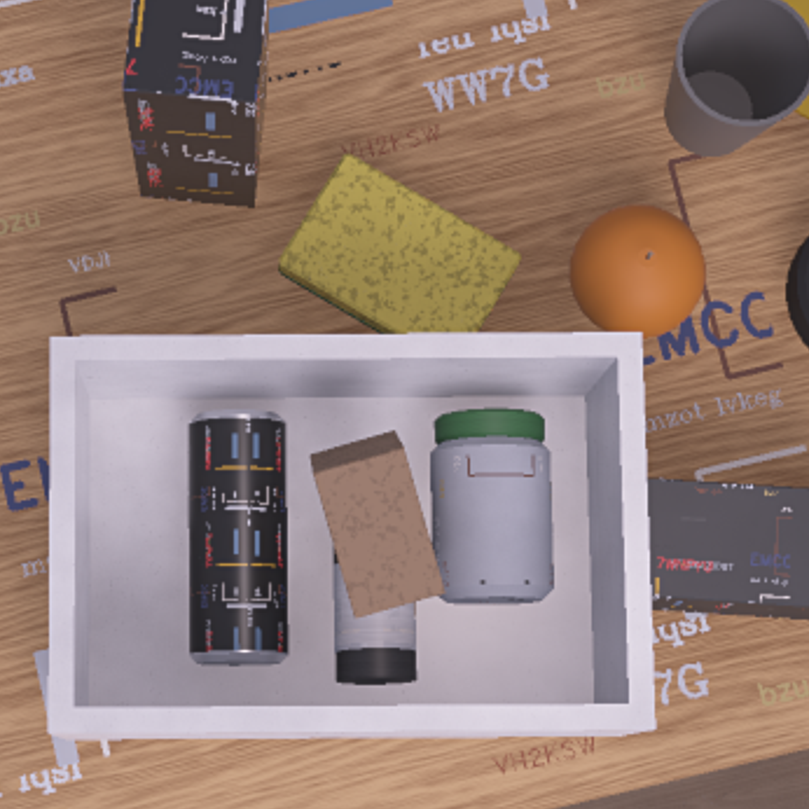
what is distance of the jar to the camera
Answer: 124 centimeters
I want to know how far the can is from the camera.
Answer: 125 centimeters
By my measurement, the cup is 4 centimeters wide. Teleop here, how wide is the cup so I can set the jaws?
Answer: 4 centimeters
